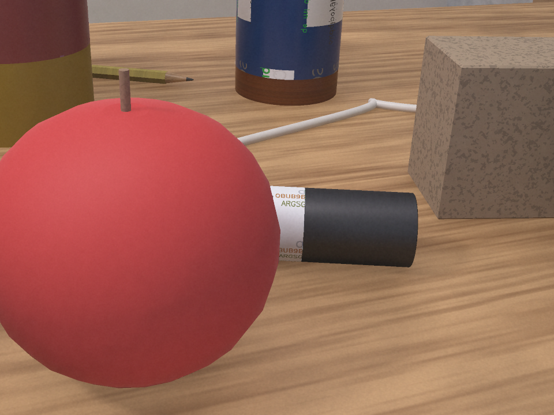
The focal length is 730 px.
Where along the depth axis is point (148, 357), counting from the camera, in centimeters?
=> Maybe 16.5 cm.
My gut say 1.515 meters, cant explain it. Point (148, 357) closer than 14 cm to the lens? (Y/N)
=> N
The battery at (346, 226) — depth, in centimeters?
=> I'd estimate 24.2 cm.
